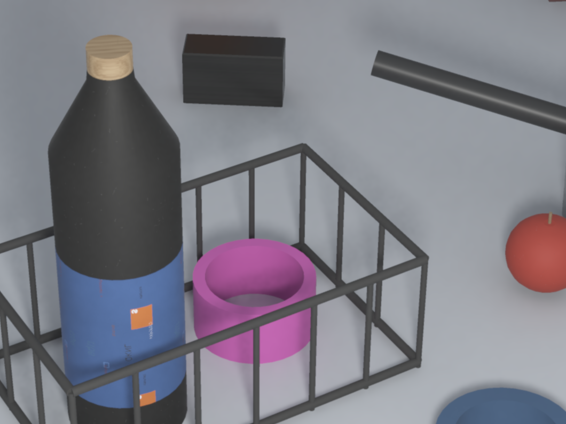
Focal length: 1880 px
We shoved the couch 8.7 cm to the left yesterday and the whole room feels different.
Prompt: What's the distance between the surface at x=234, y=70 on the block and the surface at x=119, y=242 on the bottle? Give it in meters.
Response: Around 0.48 meters, point to point.

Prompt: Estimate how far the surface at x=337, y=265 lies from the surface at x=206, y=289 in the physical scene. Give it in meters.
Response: 0.12 meters or so.

